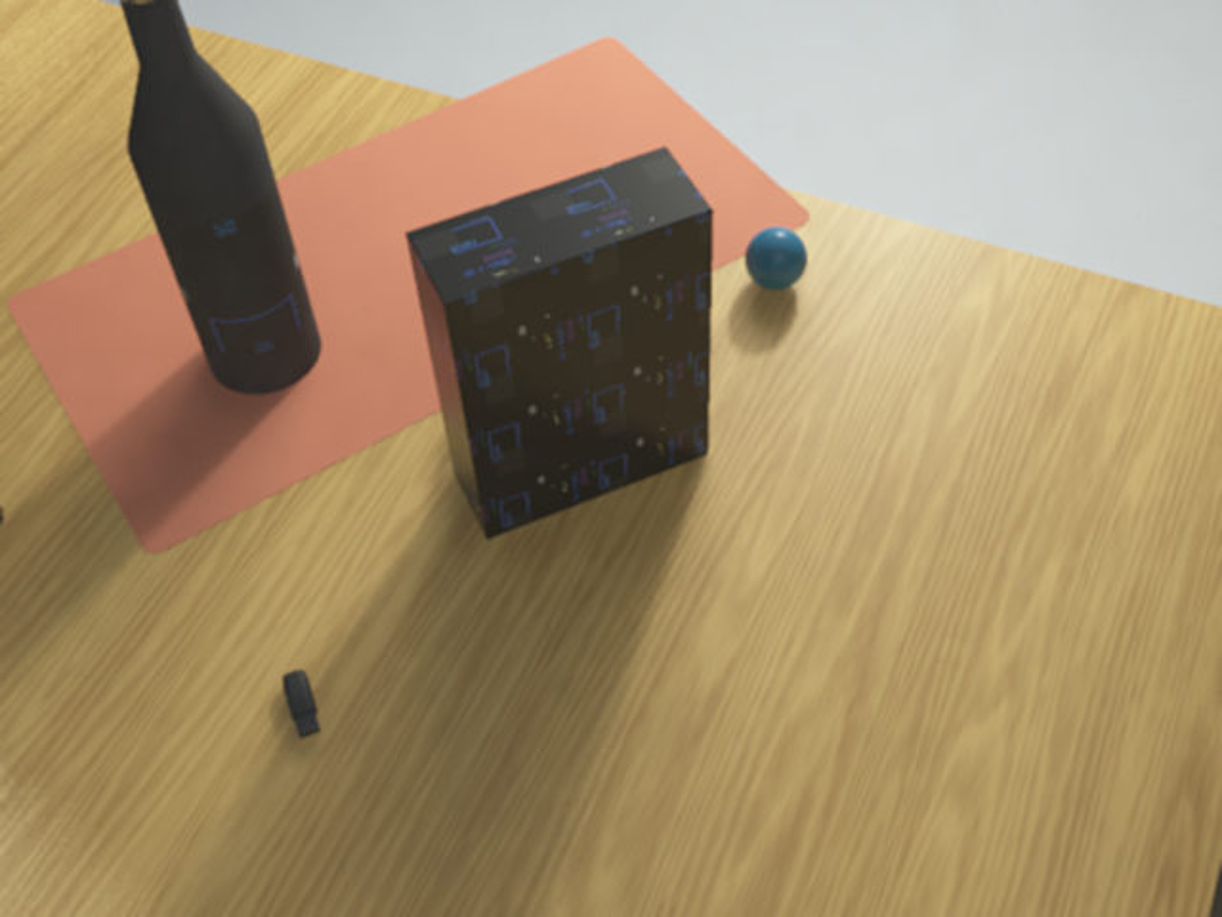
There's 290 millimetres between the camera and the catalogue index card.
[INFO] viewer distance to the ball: 982 millimetres
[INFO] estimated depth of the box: 792 millimetres
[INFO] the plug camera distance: 821 millimetres
